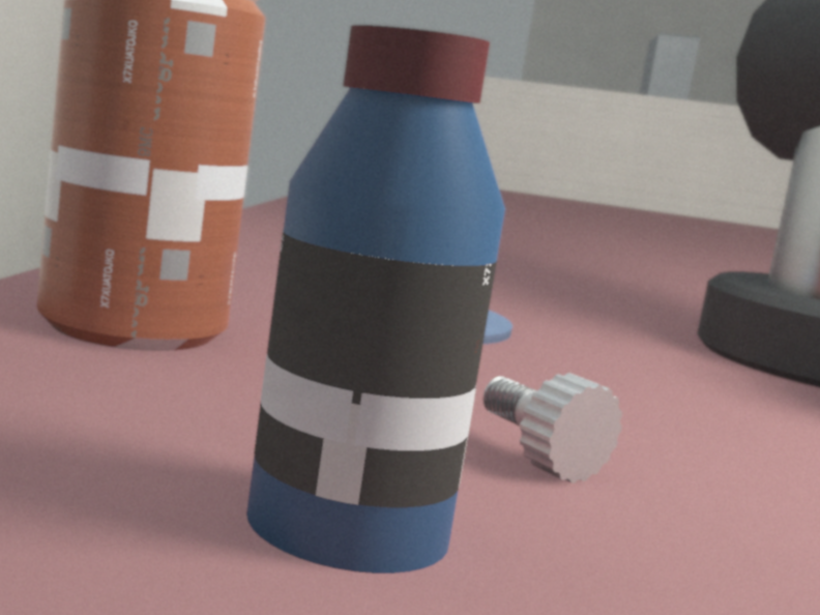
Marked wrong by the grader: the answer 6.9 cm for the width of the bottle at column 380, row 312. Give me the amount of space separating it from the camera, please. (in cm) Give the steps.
Physical span ≈ 4.5 cm
Opposite edges: (275, 284), (486, 314)
Span in the image = √((486 - 275)² + (314 - 284)²) = 213 px
Focal length ≈ 1050 px
Distance = focal length · physical span / span in the image = 1050 · 4.5 / 213 = 22.2 cm
